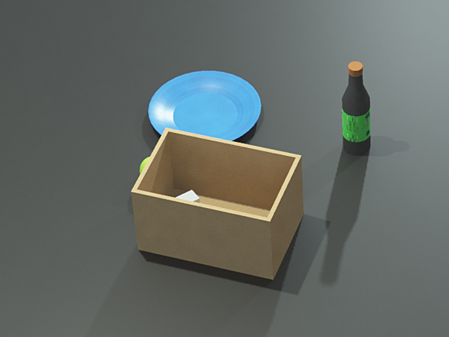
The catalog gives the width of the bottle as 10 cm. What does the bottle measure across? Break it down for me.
True span ≈ 10.0 cm (given)
There's nothing to calculate: the width is 10.0 cm.
